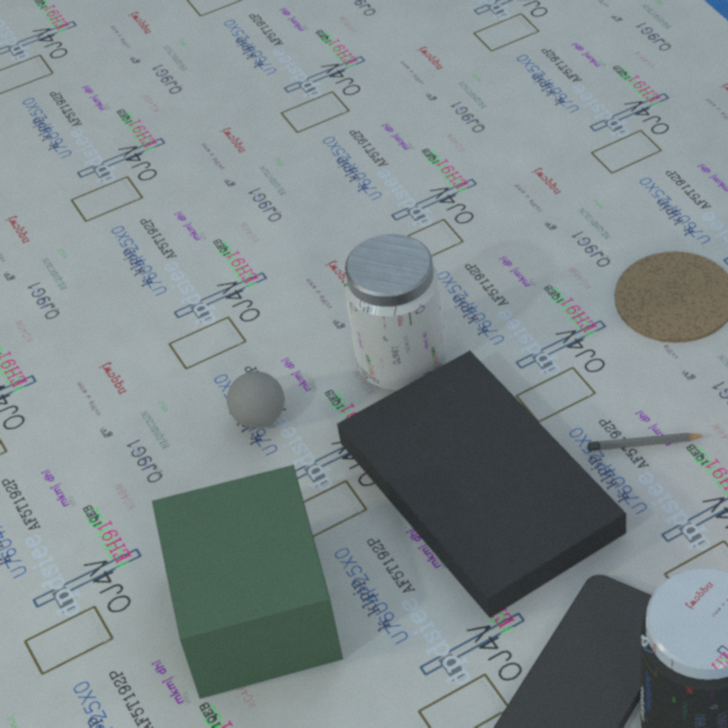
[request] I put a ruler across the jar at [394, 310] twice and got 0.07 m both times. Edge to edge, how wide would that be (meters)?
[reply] 0.07 m
